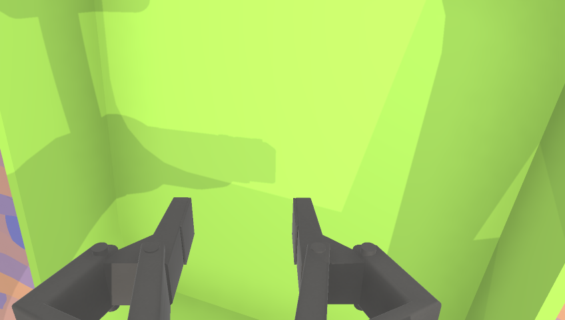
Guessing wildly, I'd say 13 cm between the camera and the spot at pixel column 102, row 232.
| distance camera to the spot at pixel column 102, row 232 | 27 cm. |
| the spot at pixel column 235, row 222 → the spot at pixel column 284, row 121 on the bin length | 7 cm. |
